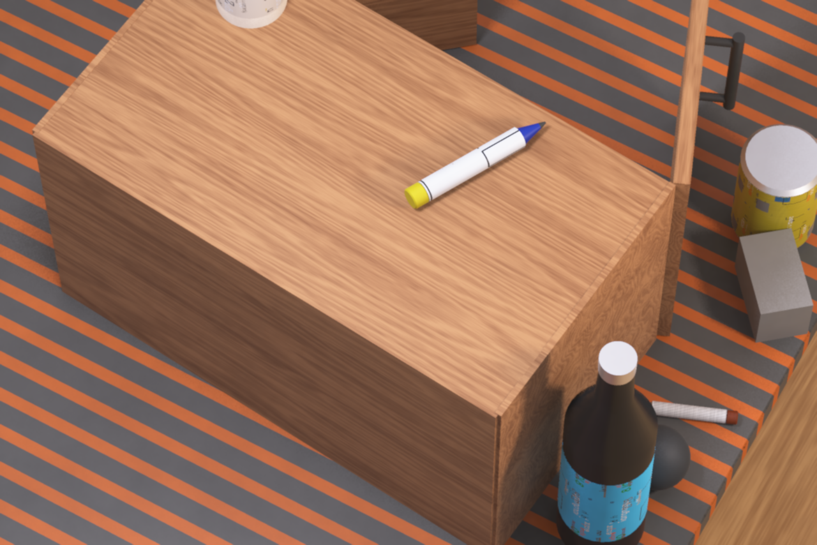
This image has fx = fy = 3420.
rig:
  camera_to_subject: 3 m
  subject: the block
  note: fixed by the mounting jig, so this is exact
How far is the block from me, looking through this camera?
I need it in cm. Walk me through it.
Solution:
Depth ≈ 300.0 cm (as stated)
There's nothing to calculate: the depth is 300.0 cm.
